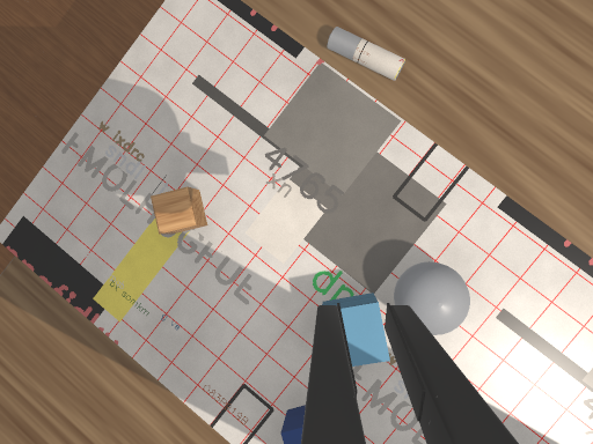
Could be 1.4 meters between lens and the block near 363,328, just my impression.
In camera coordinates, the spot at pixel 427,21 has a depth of 0.26 meters.
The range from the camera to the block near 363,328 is 0.22 meters.
